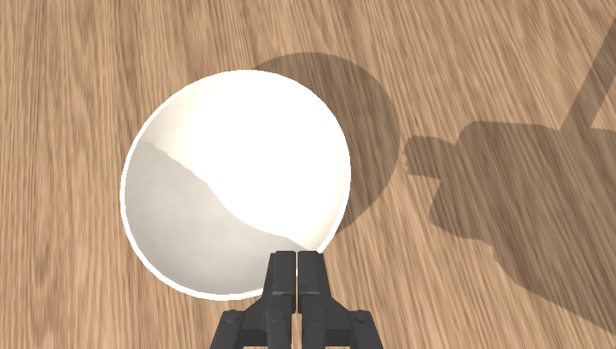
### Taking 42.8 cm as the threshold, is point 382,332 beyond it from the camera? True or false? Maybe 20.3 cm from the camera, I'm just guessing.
False.

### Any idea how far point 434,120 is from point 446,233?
The vector from point 434,120 to point 446,233 has a length of 8.5 cm.

